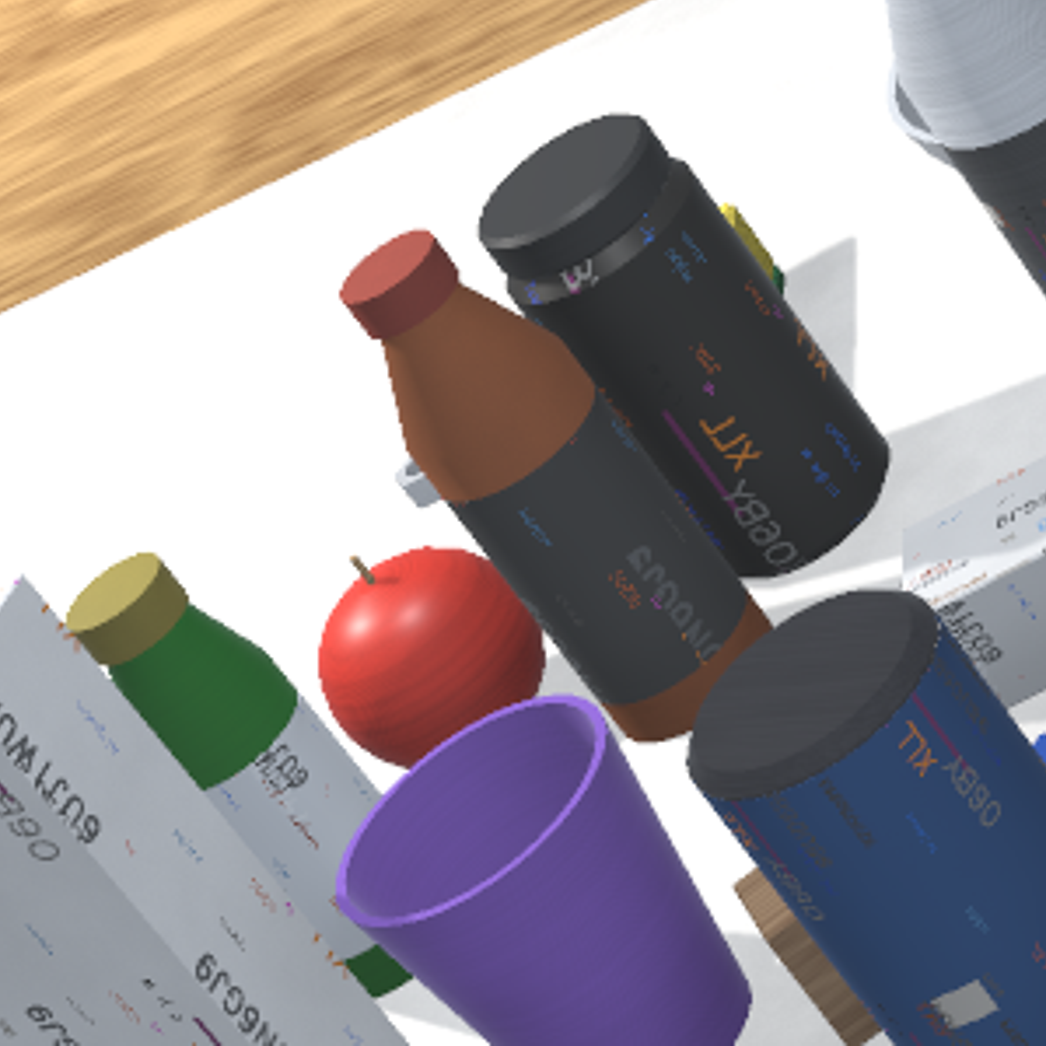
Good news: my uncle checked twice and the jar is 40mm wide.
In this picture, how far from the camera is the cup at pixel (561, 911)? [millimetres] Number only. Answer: 937
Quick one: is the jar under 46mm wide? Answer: yes
